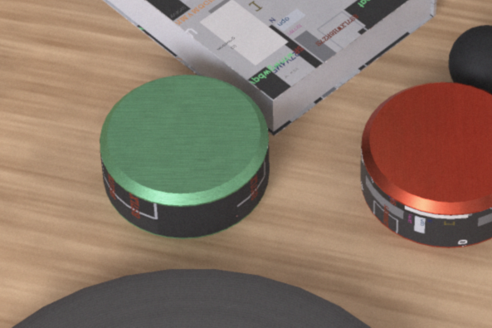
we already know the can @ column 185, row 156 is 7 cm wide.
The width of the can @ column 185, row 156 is 7 cm.
